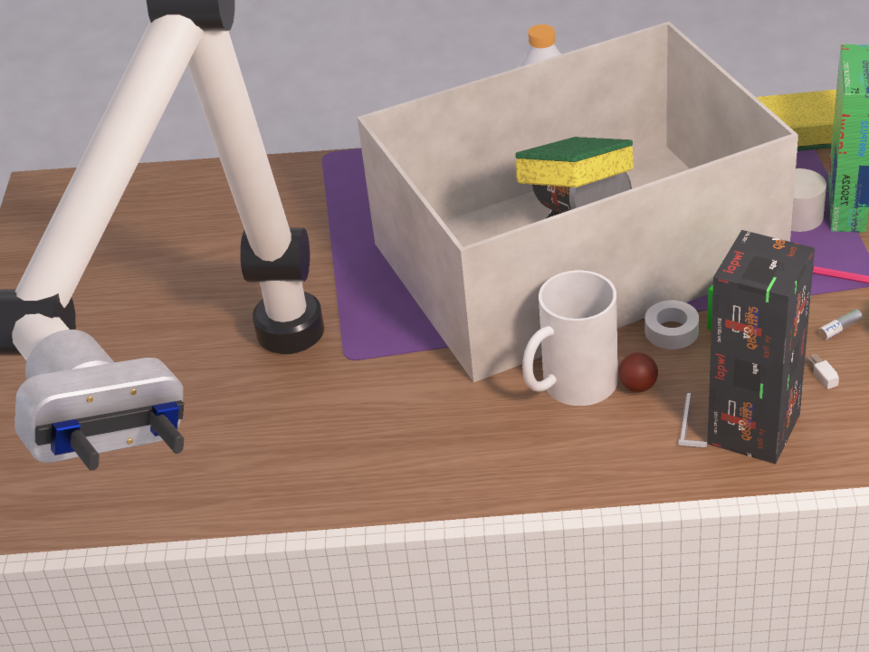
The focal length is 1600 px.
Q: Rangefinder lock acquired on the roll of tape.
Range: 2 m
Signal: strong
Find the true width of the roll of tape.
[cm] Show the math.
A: Depth ~ 200.0 cm (from the question)
Opposite edges: (644, 325), (698, 325)
Span in pixels = 698 - 644 = 54 px
True span = depth * span in pixels / focal length = 200.0 * 54 / 1600 = 6.8 cm
